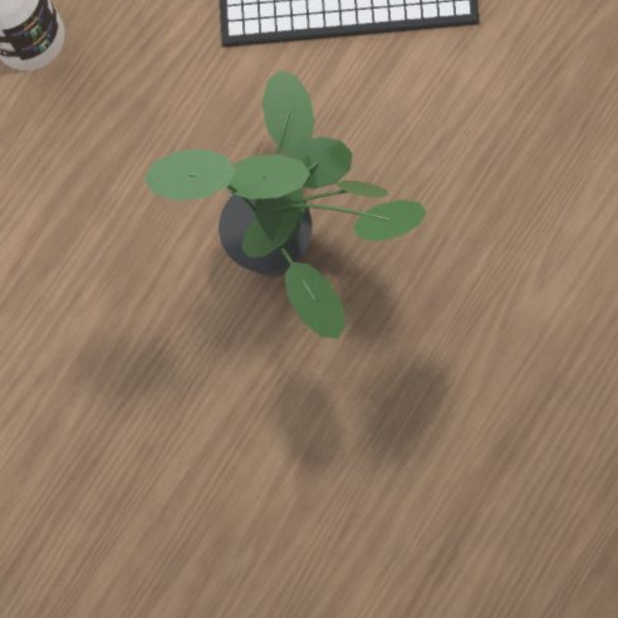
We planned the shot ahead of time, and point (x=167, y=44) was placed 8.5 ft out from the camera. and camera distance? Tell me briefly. Depth: 8.5 ft.
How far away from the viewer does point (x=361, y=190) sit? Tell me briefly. That's 7.6 ft.
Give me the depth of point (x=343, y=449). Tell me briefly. 8.2 ft.
